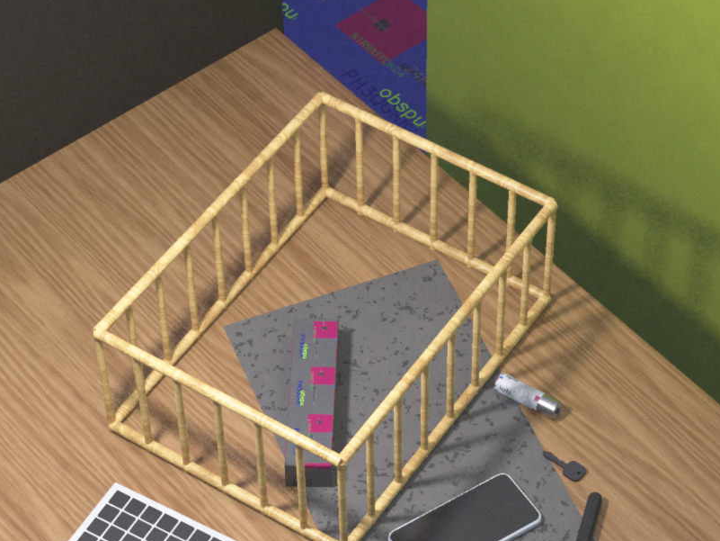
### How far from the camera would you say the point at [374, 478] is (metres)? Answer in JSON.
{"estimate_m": 2.25}

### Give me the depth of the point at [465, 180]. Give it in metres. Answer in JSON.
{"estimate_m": 3.15}

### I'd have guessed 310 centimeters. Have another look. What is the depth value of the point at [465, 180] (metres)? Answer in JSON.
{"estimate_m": 3.15}

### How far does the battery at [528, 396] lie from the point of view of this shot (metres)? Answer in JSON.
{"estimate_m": 2.39}

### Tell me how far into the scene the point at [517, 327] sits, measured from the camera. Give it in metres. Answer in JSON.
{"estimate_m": 2.46}

